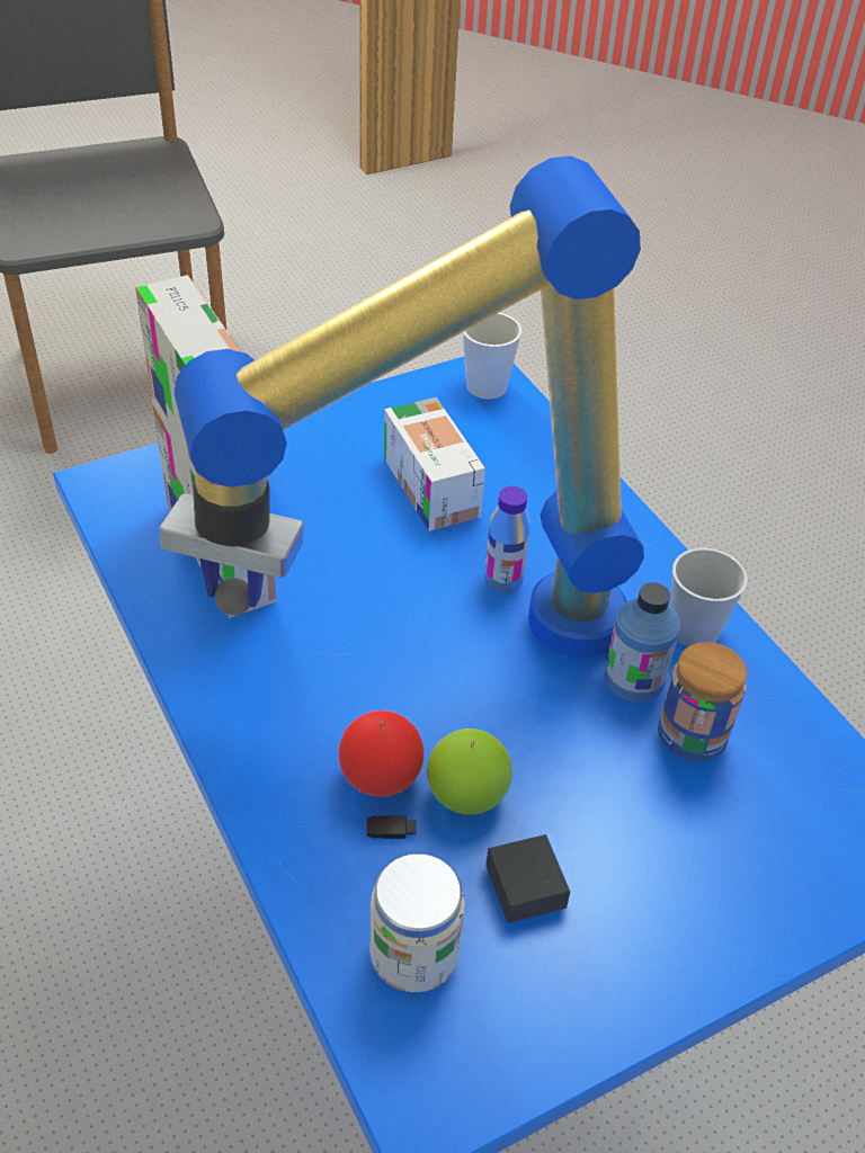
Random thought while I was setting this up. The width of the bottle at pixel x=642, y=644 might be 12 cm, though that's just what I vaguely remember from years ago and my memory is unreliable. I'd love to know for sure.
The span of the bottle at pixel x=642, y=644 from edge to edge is 6.2 cm.
